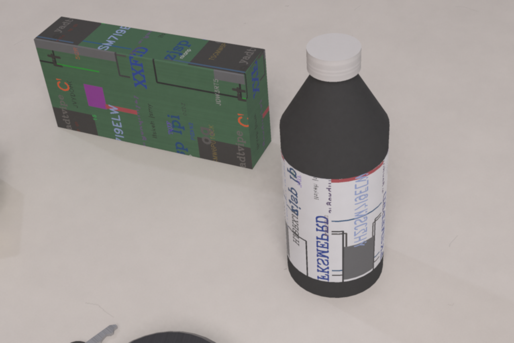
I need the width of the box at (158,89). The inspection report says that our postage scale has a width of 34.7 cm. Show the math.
Distance ≈ 63.5 cm
Opposite edges: (143, 145), (161, 32)
Size in the image = √((161 - 143)² + (145 - 32)²) = 114 px
Focal length ≈ 790 px
True size = distance × size in the image / focal length = 63.5 × 114 / 790 = 9.2 cm
